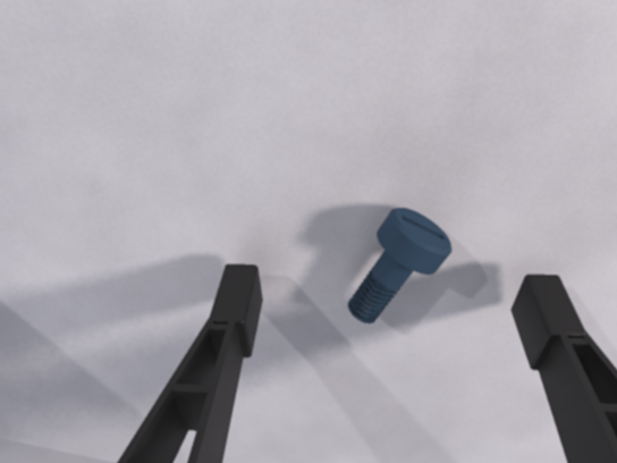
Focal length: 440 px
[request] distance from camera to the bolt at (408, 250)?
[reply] Roughly 0.109 m from the viewpoint.
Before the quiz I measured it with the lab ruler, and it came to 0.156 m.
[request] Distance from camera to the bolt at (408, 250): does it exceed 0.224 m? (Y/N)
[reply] N
